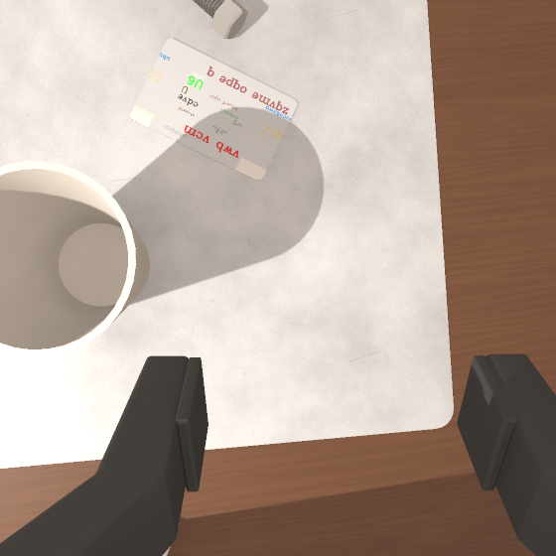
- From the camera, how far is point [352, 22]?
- 31.5 cm
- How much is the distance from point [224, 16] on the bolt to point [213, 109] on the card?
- 5.1 cm
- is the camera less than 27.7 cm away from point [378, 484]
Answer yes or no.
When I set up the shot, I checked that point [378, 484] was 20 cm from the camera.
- yes
